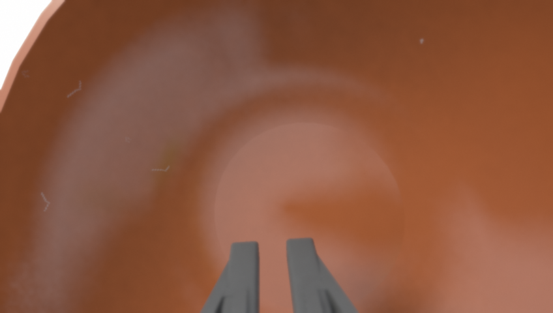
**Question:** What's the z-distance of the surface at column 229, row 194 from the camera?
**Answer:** 5.6 inches from the camera.

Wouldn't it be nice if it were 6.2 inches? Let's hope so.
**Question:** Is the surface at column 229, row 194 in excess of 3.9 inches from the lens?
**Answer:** Yep.

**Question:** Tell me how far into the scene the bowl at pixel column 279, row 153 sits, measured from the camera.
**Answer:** About 5.3 inches from the camera.

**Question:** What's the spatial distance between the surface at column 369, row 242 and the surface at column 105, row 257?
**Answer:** approx 3.9 inches

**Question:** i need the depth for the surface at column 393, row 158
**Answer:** The depth is 4.9 inches.

